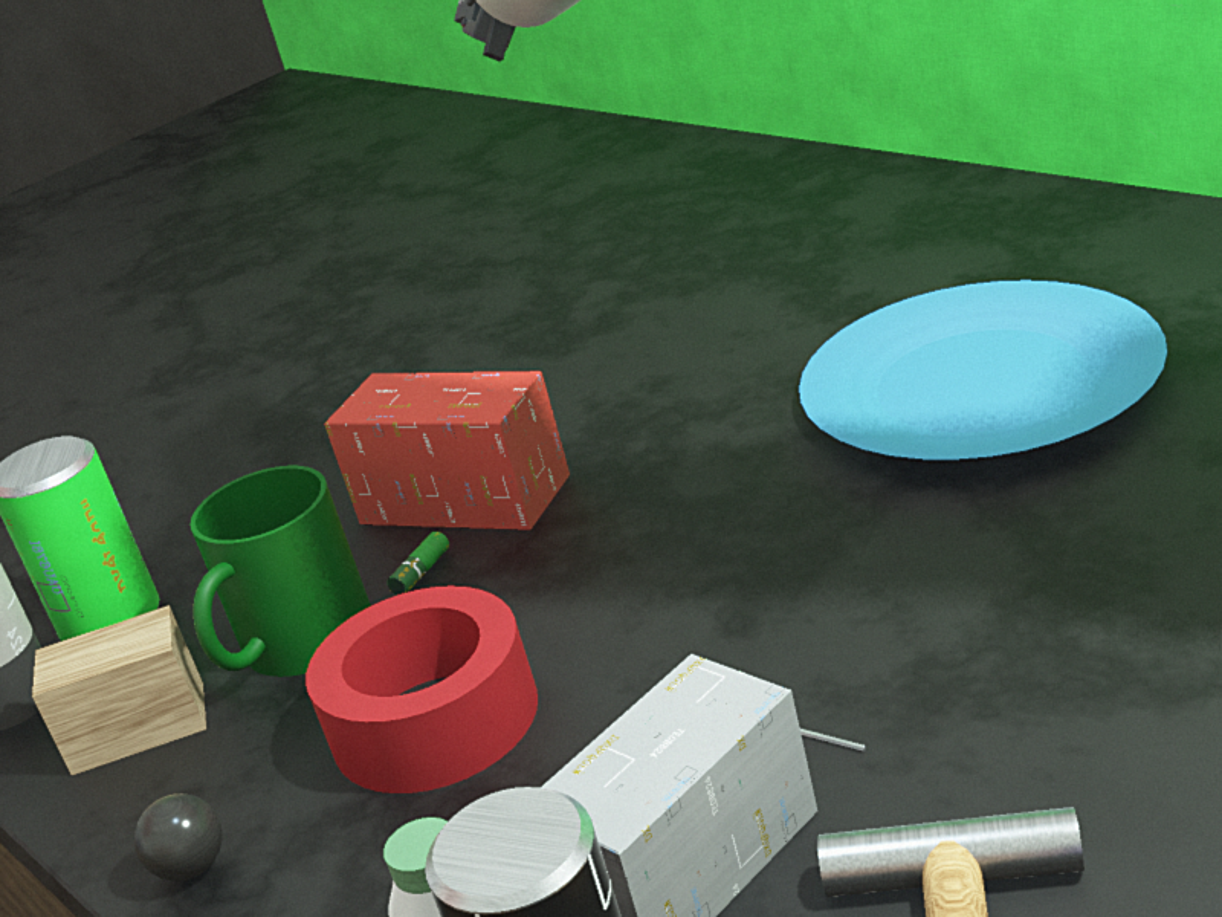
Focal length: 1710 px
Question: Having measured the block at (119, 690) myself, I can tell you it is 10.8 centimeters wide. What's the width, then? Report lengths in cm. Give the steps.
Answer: Physical size = 10.8 cm (your figure)
No estimate is needed, so the answer is 10.8 cm.
